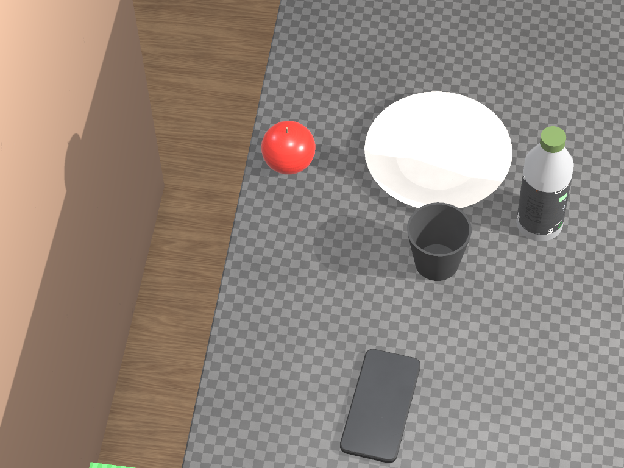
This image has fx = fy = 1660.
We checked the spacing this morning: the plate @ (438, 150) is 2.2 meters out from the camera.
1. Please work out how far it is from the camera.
2.2 meters.
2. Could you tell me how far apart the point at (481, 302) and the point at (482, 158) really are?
0.22 meters.
